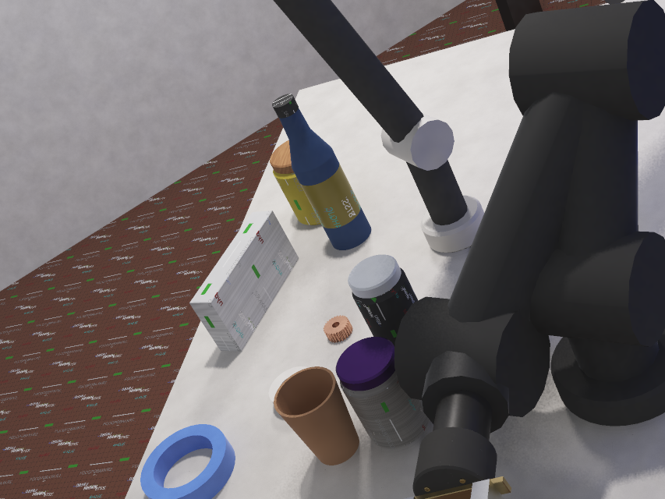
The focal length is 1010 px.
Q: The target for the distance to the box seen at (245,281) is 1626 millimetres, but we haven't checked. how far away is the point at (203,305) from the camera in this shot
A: 1280 millimetres.
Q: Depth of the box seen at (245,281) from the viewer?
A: 1330 millimetres.
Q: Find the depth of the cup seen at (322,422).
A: 1044 millimetres.
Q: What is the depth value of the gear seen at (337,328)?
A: 1248 millimetres.
